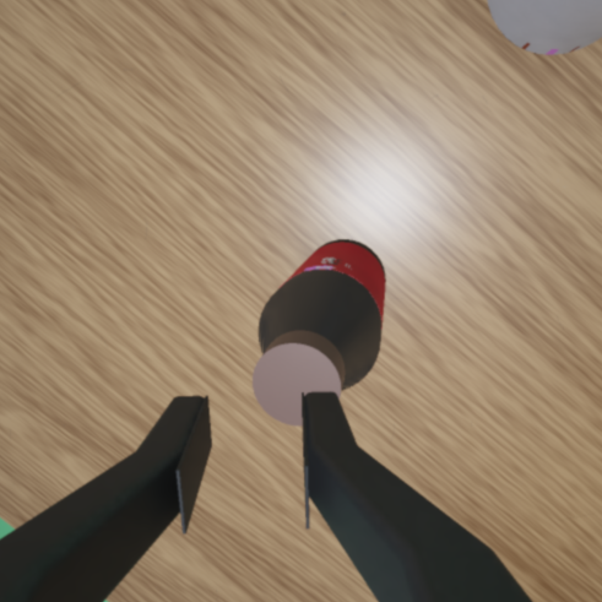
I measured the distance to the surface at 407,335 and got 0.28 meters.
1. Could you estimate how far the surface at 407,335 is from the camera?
0.28 meters
